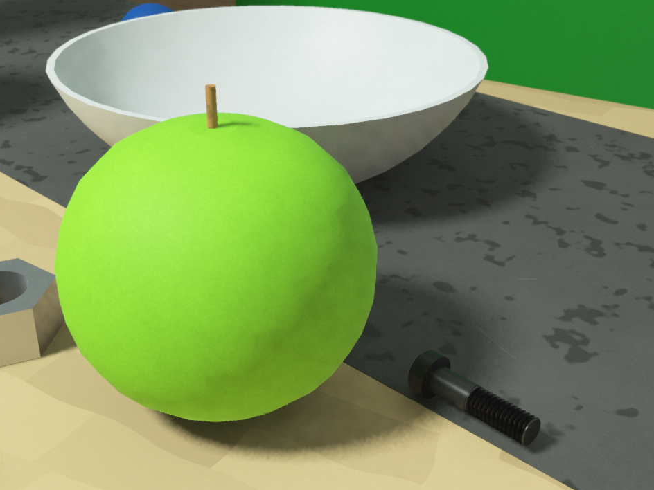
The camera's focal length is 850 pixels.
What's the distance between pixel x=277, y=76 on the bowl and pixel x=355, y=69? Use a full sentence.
From pixel x=277, y=76 on the bowl to pixel x=355, y=69 it is 4 cm.

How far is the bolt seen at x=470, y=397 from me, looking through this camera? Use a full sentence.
Seen from the camera, the bolt seen at x=470, y=397 lies at a depth of 21.9 cm.

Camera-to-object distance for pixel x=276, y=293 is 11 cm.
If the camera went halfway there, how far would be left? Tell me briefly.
Going by the figure you gave, it's 5.5 cm.

